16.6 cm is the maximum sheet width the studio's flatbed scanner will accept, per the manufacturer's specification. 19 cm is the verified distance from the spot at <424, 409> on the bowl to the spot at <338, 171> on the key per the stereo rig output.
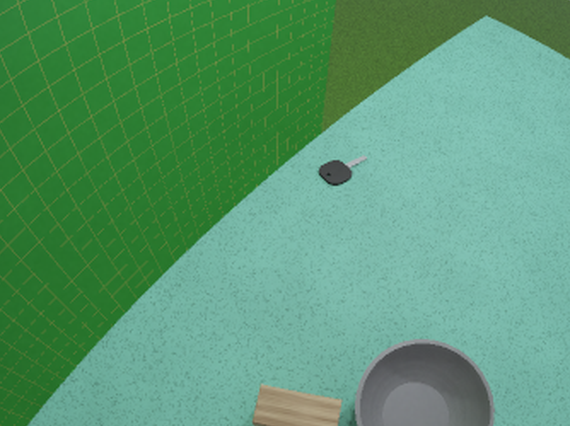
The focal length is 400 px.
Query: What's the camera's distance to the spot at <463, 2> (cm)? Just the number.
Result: 196.4
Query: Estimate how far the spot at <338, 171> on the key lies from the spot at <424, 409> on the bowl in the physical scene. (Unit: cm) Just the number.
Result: 19
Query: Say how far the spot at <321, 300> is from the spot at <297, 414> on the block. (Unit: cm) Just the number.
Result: 8.4
